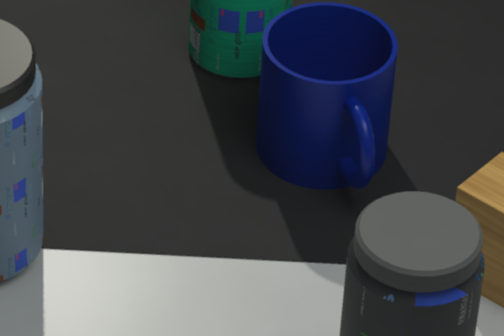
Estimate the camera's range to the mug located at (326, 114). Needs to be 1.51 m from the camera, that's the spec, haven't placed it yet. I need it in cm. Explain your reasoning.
Actual size ≈ 11.6 cm
Endpoints: (314, 188), (334, 2)
Size in the image = √((334 - 314)² + (188 - 2)²) = 187 px
Focal length ≈ 2540 px
Distance from the camera = focal length × actual size / size in the image = 2540 × 11.6 / 187 = 157.6 cm
